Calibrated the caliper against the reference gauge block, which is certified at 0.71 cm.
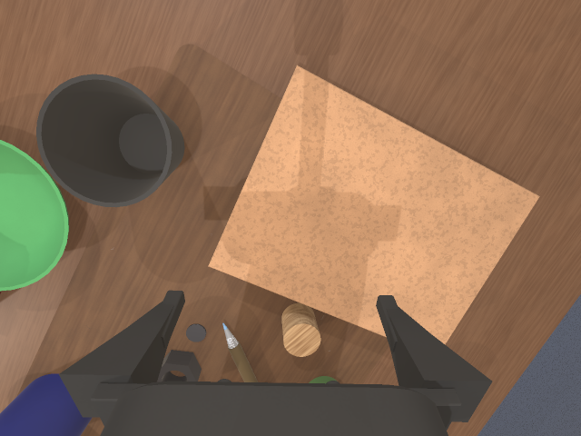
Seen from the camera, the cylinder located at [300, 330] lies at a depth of 28 cm.
